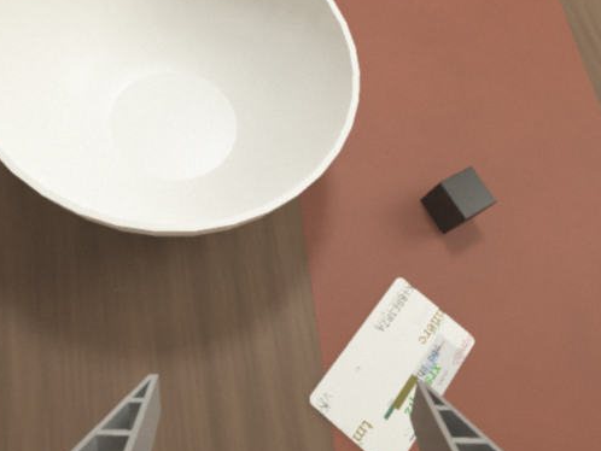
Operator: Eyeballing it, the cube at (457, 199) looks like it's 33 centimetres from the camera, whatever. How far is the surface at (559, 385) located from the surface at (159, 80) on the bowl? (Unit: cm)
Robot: 28.3
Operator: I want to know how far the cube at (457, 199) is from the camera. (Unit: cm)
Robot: 27.5
